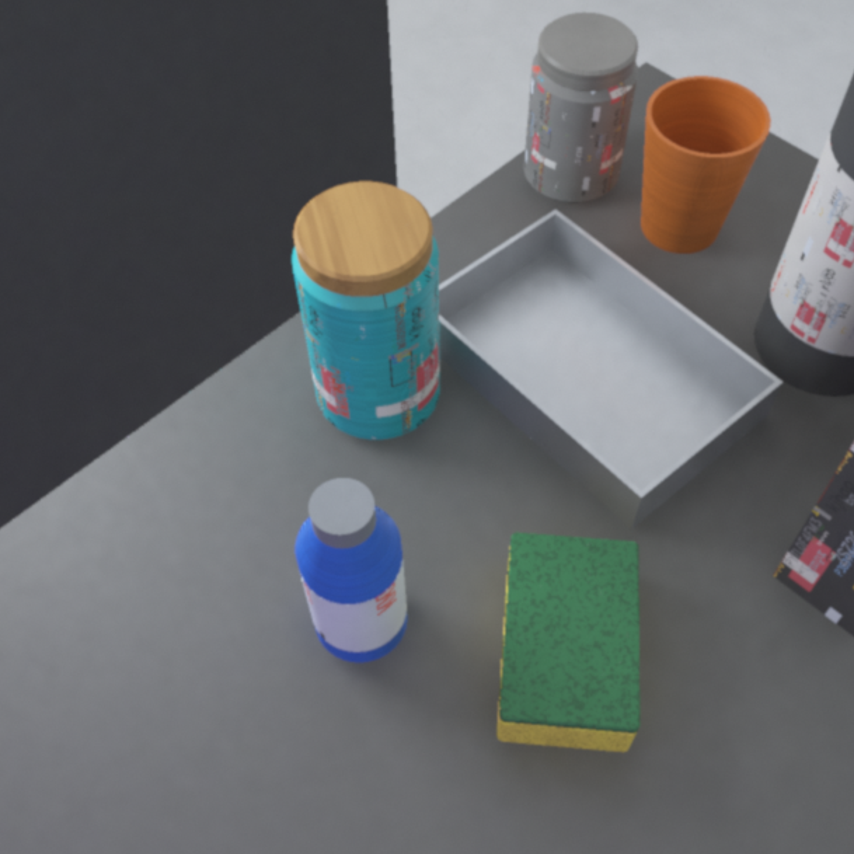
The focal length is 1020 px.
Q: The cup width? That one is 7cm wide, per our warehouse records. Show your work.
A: Real span ≈ 7.0 cm (your figure)
Answer: 7.0 cm
